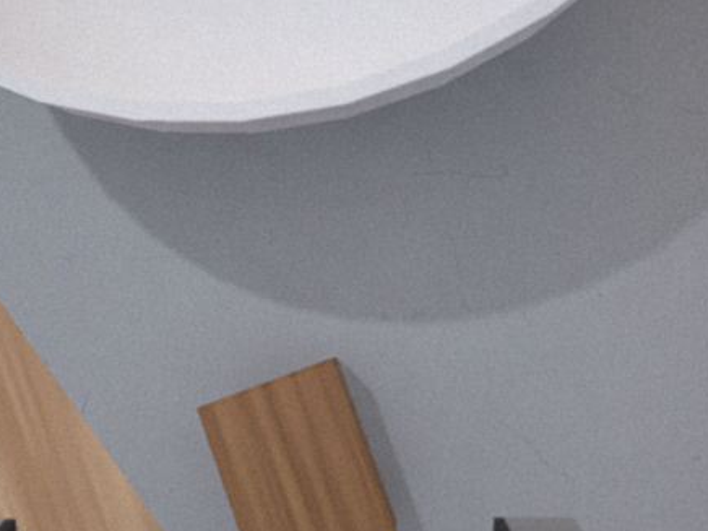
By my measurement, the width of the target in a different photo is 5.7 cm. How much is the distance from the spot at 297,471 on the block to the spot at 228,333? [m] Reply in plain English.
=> About 0.038 m.
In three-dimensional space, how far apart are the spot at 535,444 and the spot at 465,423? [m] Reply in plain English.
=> Straight line: 0.016 m.
